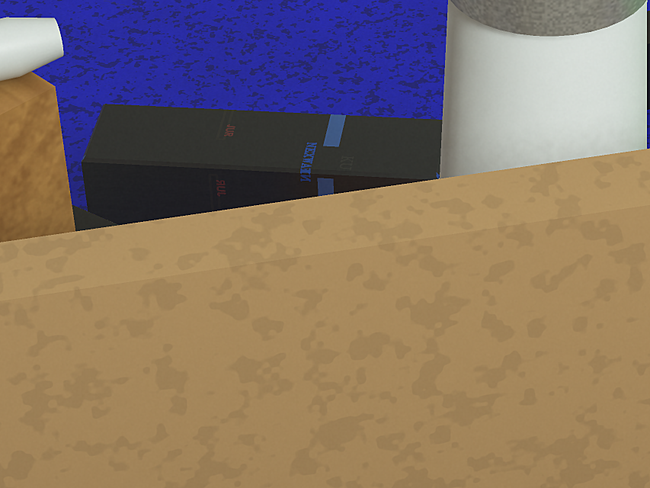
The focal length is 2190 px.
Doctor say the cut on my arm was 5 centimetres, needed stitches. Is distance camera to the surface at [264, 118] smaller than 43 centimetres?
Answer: No
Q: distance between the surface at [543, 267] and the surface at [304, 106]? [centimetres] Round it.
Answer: 41
